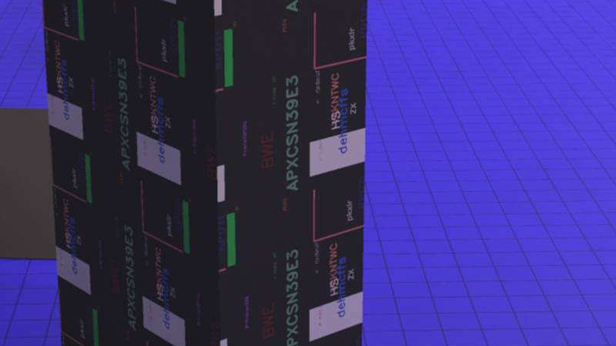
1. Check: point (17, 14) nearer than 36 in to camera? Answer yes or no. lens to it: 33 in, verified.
yes
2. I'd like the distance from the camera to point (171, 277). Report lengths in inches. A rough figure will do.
15
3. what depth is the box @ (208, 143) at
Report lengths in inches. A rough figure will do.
14
